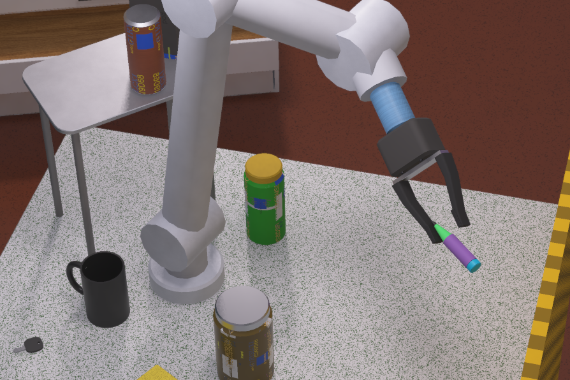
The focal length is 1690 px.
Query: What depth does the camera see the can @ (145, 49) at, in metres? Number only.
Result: 2.43
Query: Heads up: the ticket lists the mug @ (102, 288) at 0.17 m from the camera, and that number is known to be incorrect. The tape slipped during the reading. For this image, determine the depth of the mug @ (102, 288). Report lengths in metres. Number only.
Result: 2.51
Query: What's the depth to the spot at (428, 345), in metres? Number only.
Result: 2.53
